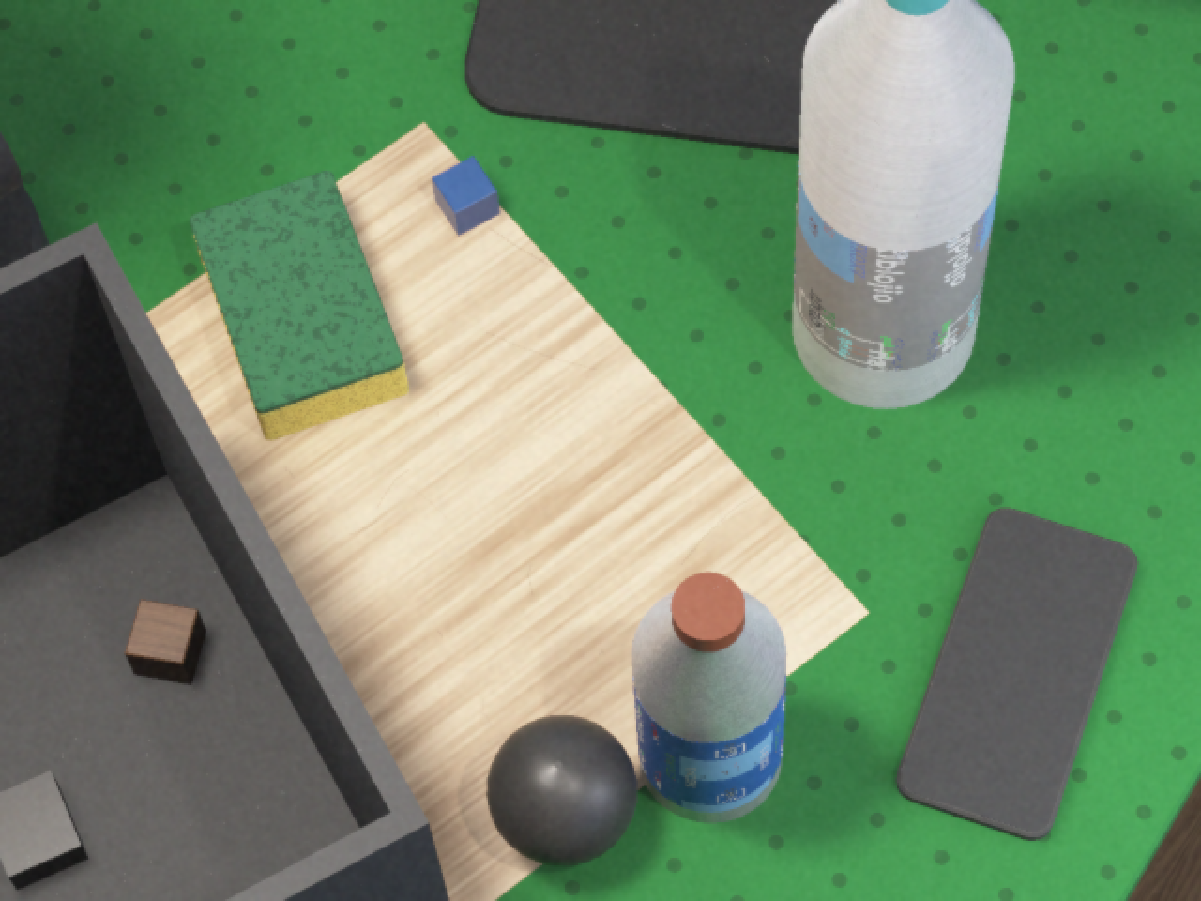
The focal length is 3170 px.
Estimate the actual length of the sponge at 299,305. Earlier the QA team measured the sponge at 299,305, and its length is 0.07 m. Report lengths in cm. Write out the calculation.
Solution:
Real size ~ 7.0 cm (given)
No estimate is needed, so the answer is 7.0 cm.
